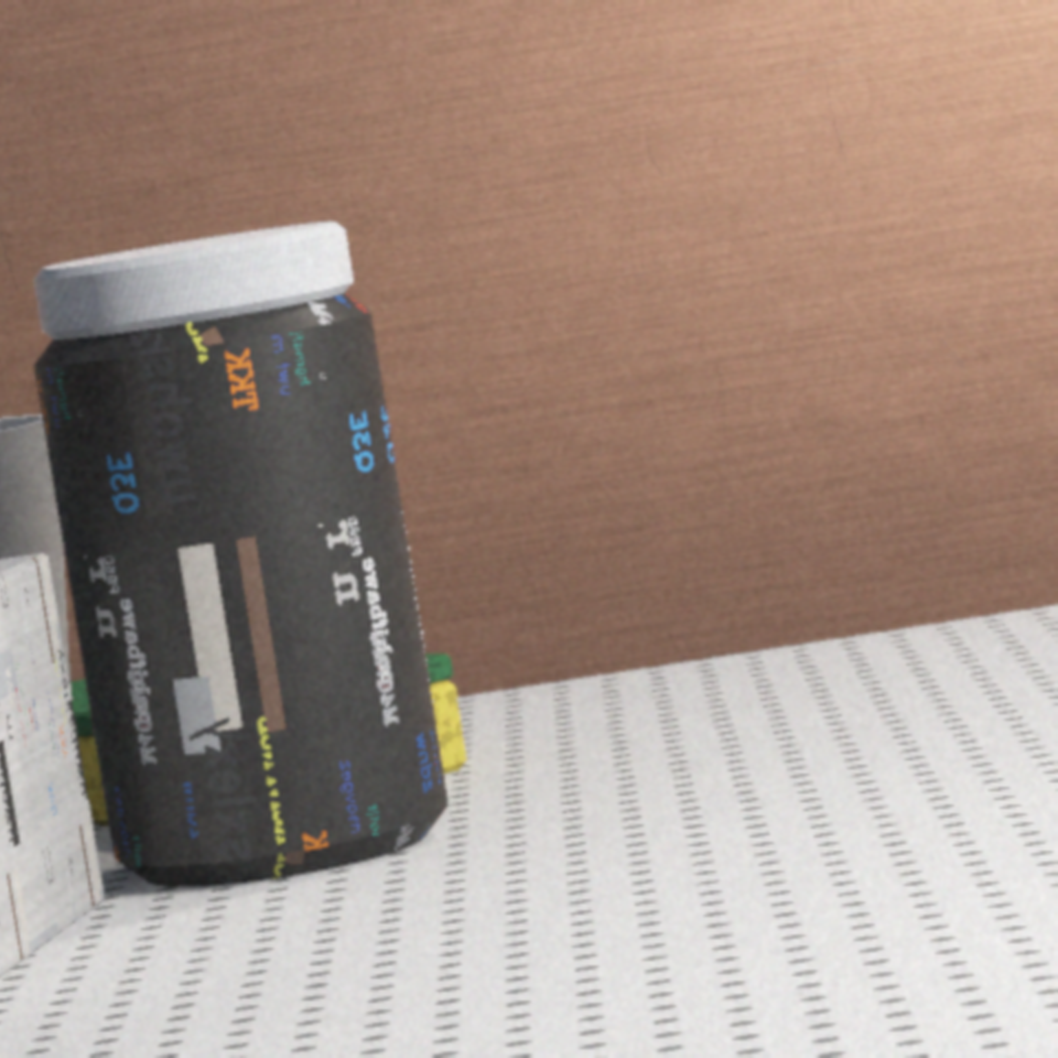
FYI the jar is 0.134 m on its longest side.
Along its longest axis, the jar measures 0.134 m.
